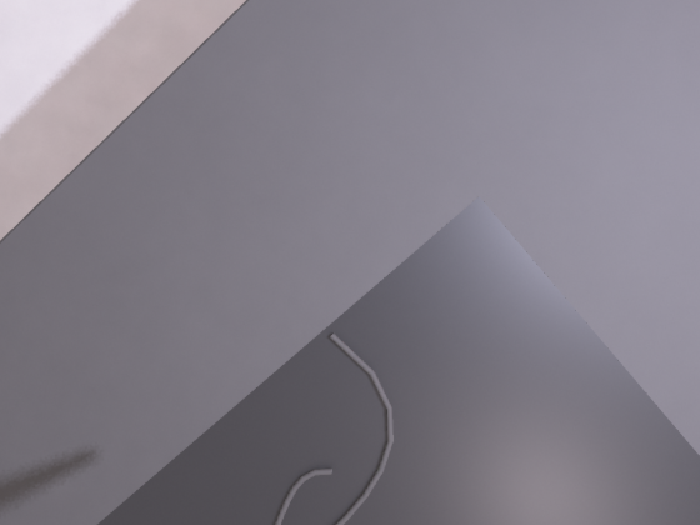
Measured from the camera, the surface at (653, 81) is 15.5 inches away.
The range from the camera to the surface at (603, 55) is 15.5 inches.
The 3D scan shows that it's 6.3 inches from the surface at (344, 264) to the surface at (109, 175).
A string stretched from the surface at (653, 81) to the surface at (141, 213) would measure 13.1 inches.
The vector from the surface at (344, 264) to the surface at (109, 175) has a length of 6.3 inches.
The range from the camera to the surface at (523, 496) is 16.9 inches.
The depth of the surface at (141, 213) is 16.7 inches.
